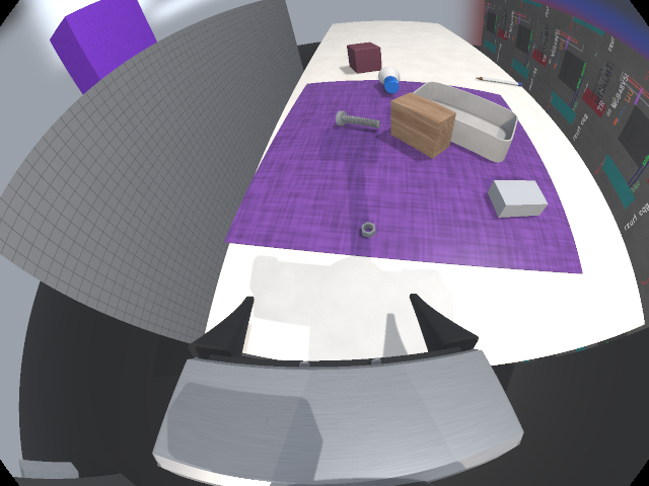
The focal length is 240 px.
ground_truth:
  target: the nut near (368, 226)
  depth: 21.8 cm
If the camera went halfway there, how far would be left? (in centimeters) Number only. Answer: 10.9
